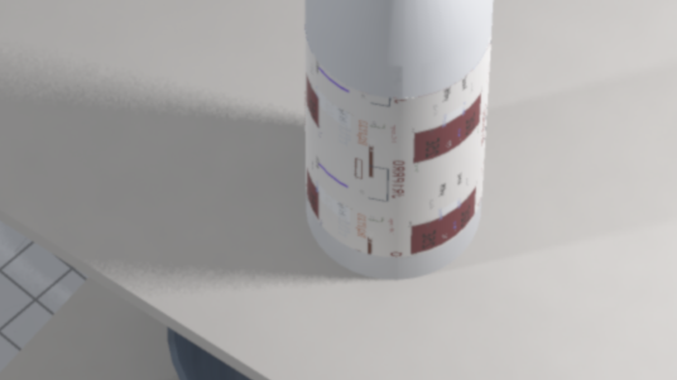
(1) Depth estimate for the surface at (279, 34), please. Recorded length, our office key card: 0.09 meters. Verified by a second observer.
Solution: 1.5 meters.
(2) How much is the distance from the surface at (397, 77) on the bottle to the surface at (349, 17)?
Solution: 0.03 meters.
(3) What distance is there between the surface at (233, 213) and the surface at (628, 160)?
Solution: 0.15 meters.
